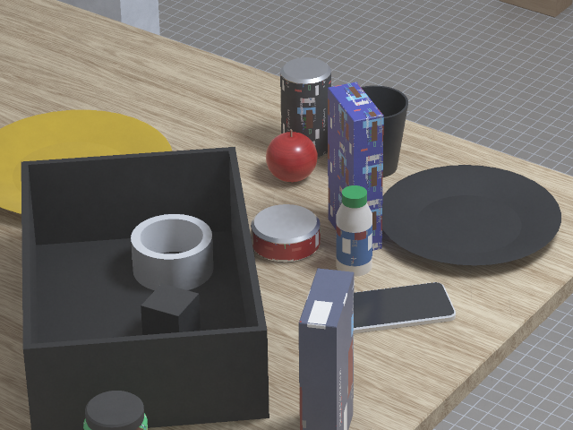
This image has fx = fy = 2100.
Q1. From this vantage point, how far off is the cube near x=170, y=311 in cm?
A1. The cube near x=170, y=311 sits about 239 cm away.

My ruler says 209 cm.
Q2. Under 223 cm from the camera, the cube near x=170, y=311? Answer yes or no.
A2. yes

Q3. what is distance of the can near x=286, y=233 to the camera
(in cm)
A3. The camera is 223 cm from the can near x=286, y=233.

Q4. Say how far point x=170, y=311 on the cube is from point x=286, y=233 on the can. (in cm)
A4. 20 cm

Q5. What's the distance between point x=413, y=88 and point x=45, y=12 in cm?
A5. Straight line: 118 cm.

